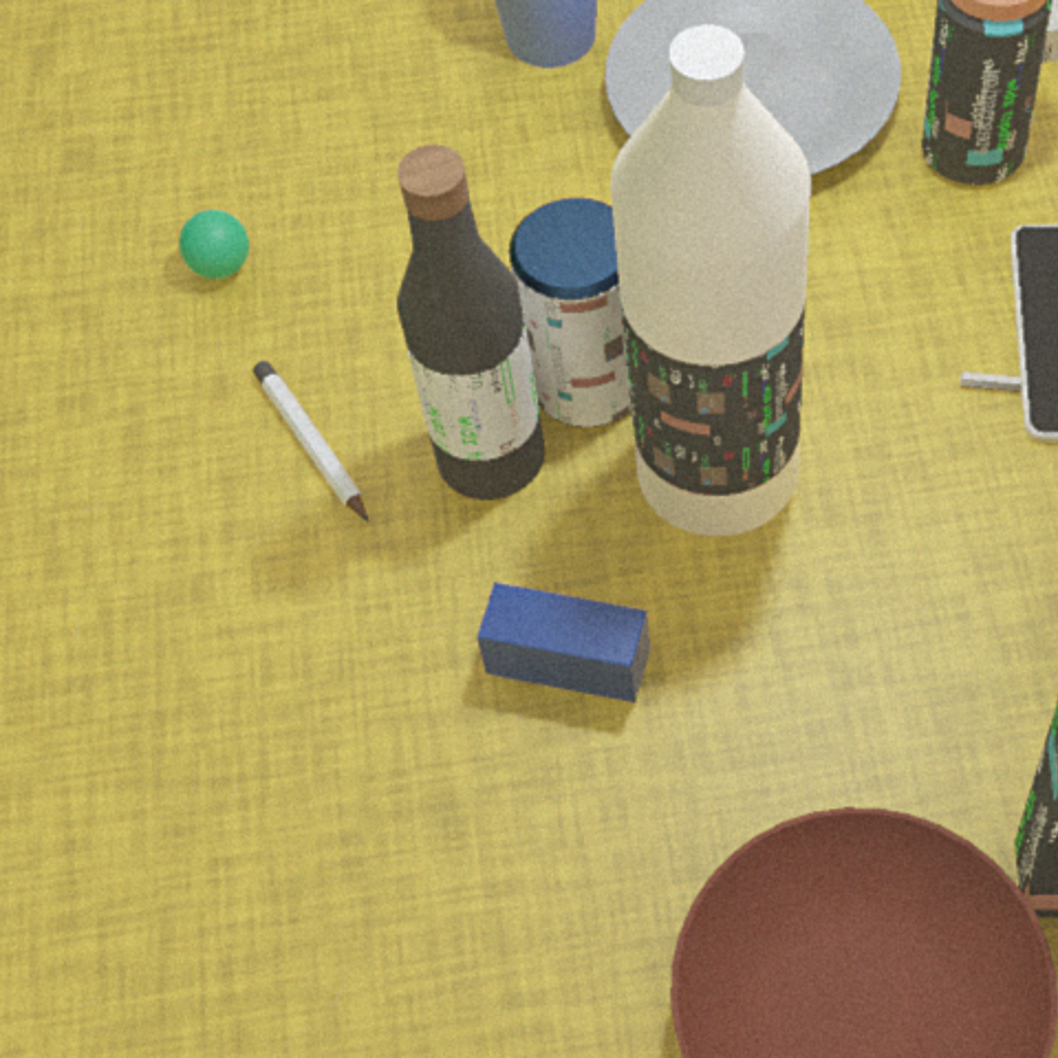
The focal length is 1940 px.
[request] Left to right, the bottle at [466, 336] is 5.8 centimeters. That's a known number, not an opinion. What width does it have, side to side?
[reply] 5.8 centimeters wide.
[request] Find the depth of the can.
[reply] It's 97.3 centimeters away.
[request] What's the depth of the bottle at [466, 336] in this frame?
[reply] Depth: 92.3 centimeters.
